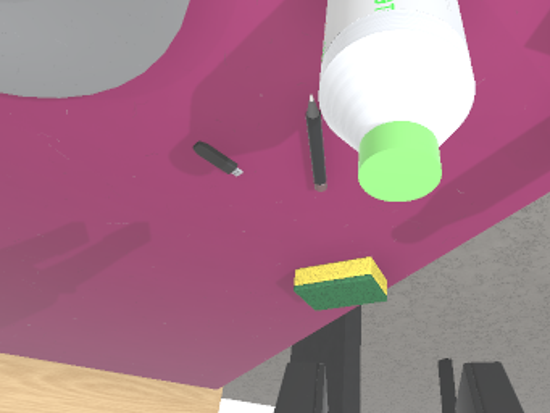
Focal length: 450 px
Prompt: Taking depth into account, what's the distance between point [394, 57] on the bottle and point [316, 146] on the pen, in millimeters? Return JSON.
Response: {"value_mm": 172}

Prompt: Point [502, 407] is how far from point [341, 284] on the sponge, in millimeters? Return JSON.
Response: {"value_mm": 368}

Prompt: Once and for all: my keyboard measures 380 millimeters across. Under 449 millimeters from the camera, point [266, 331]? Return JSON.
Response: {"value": false}

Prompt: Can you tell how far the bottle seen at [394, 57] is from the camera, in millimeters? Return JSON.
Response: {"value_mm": 155}

